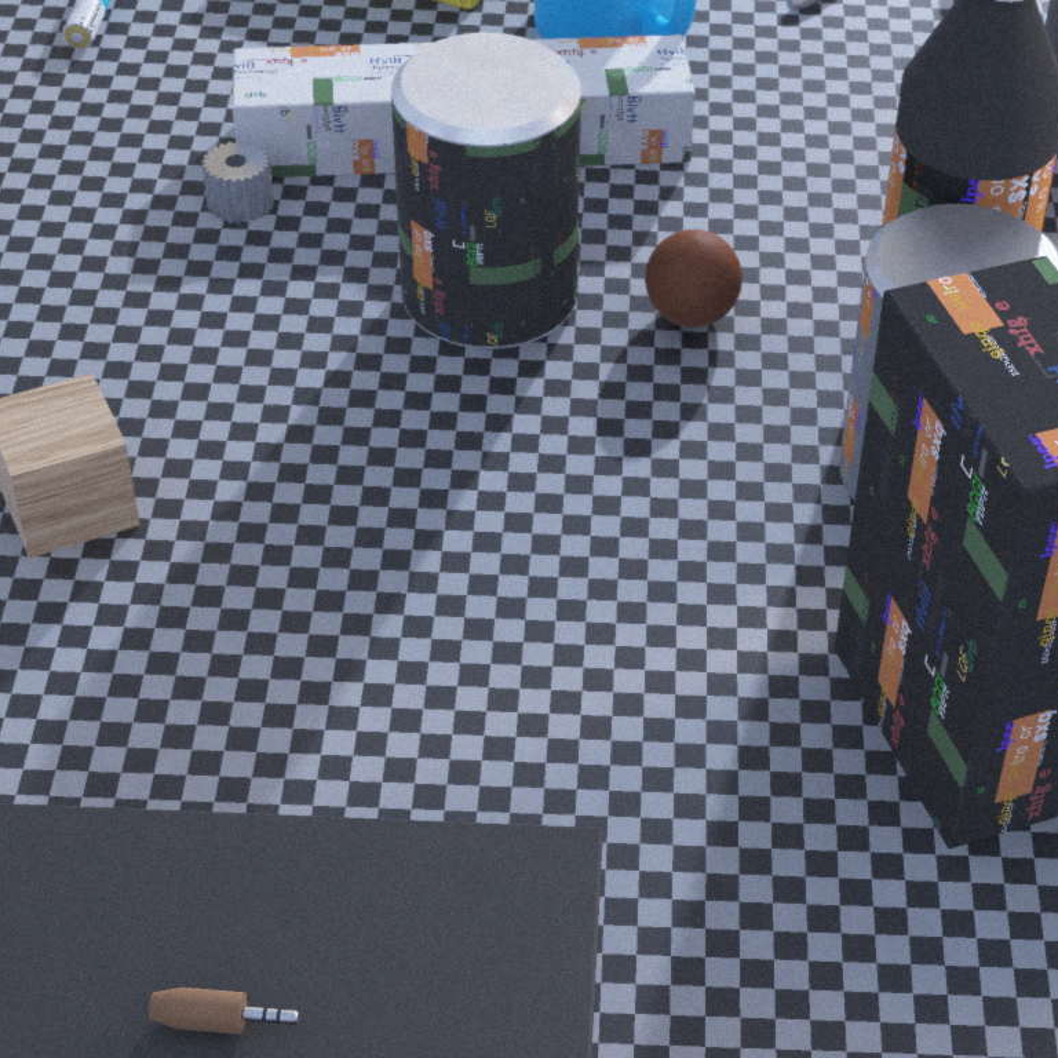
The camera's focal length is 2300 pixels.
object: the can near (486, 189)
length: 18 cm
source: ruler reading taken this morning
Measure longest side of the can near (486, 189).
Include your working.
True size ≈ 18.0 cm (given)
So the length is 18.0 cm.
